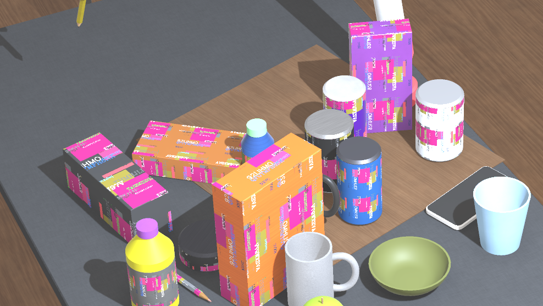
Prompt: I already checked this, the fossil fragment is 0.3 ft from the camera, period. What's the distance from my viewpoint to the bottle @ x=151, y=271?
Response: 8.3 ft.

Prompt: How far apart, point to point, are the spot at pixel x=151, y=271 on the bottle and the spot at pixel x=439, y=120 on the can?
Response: 1.7 ft.

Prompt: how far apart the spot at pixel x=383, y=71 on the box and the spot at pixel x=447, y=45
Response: 5.9 ft.

